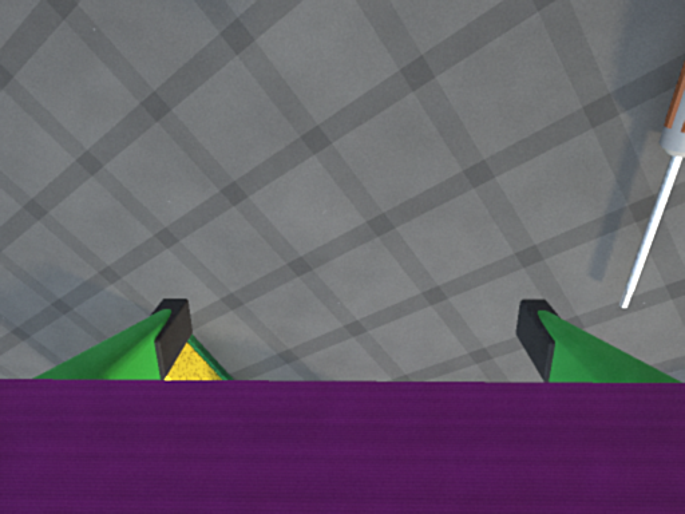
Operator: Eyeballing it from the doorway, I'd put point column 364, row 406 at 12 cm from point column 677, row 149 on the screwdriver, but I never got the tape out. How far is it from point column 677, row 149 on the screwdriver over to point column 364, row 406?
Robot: 15.6 cm
